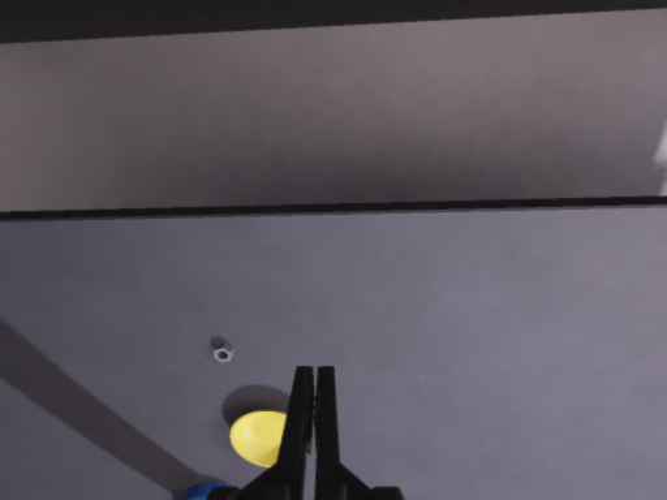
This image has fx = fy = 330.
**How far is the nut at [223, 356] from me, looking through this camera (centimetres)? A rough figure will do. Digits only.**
34

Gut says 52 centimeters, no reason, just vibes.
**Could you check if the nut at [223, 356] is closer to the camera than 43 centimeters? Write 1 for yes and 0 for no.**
1

